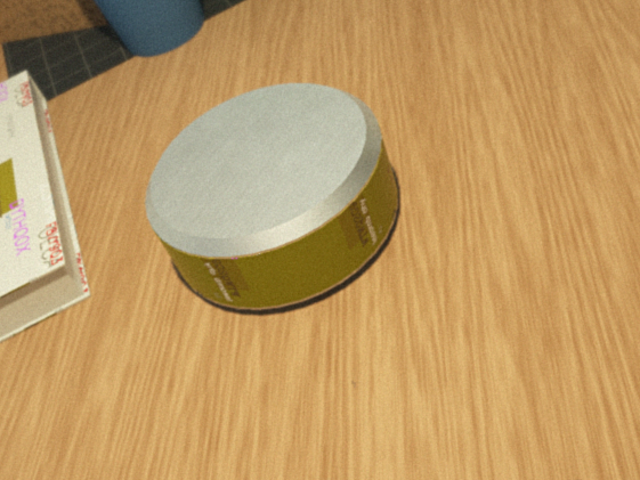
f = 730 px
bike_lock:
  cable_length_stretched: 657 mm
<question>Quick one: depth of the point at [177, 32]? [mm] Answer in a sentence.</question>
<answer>The depth is 383 mm.</answer>
